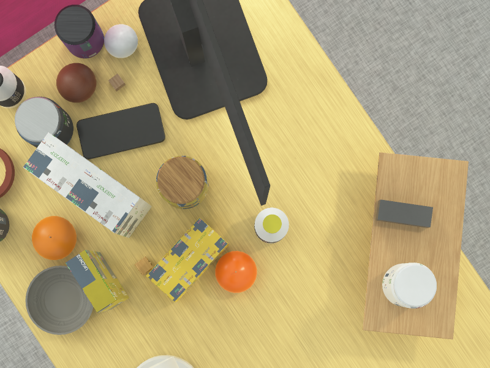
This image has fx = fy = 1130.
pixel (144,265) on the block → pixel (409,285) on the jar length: 0.47 meters
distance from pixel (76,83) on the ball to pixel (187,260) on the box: 0.35 meters
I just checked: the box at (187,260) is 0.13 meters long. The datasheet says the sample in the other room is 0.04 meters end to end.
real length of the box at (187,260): 0.13 meters
